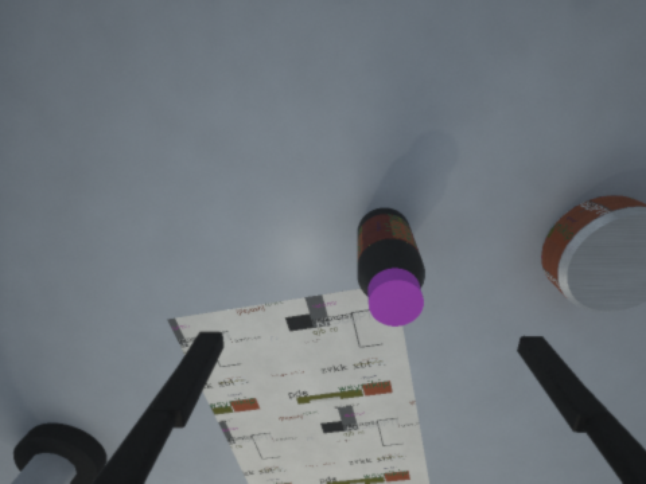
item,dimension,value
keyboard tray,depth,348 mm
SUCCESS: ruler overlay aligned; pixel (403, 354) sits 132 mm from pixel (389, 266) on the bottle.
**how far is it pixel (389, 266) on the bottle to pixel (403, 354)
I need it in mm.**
132

